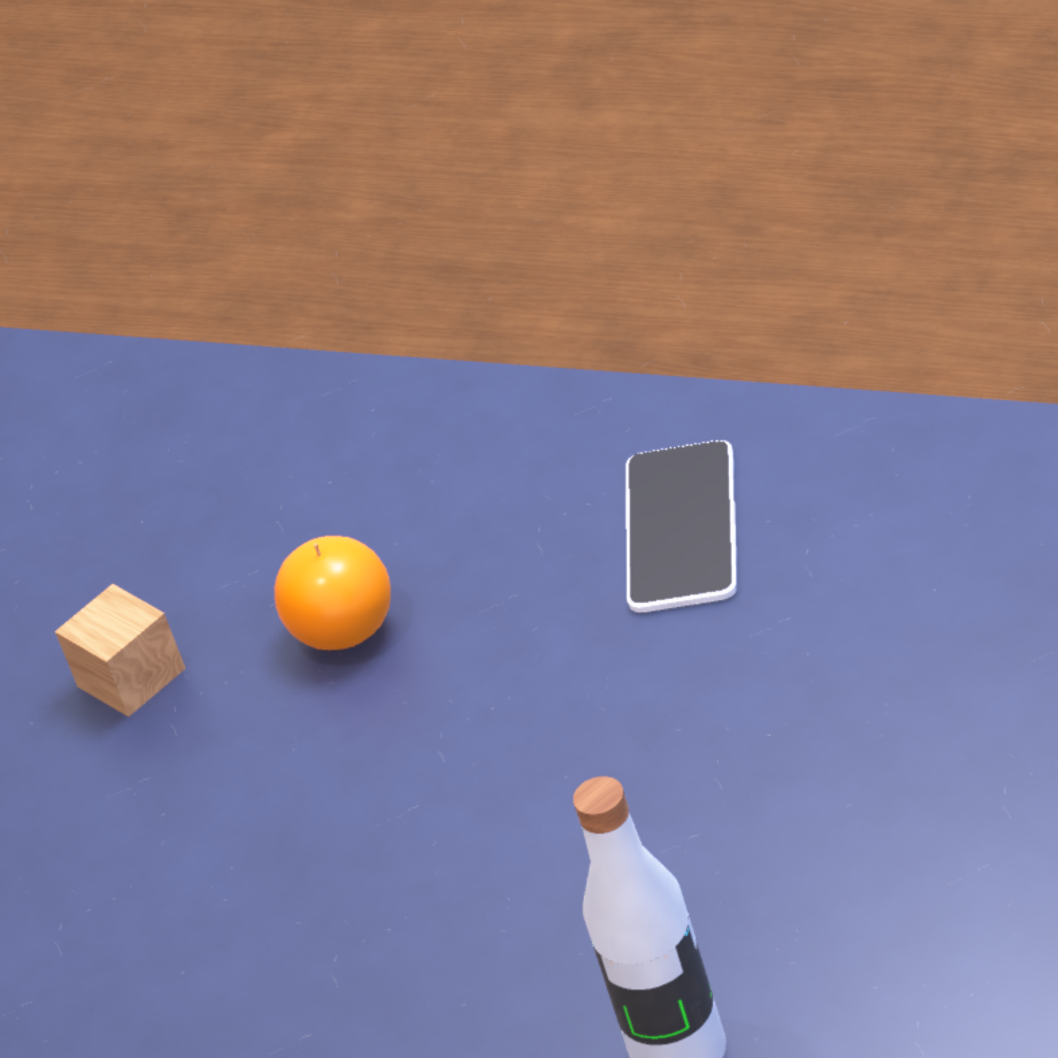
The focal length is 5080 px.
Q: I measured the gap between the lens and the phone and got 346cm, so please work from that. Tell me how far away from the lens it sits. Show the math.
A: Depth ≈ 346.0 cm (from the question)
There's nothing to calculate: the depth is 346.0 cm.
